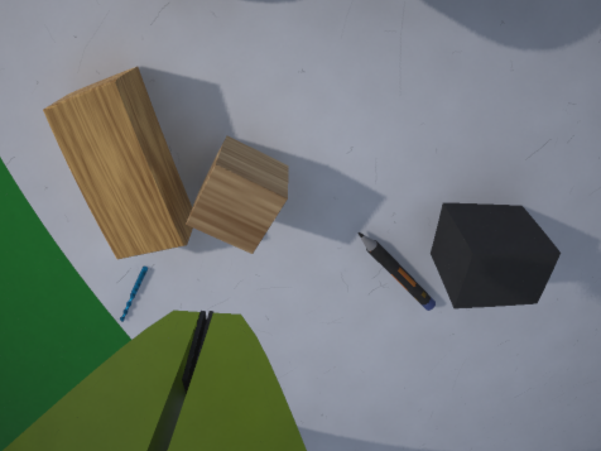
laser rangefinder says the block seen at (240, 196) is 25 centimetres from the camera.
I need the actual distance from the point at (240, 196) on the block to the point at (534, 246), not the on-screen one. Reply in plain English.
I get 21.2 centimetres.
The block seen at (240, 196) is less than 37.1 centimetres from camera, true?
yes
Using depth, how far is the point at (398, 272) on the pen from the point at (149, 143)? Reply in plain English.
It comes to 22.2 centimetres.
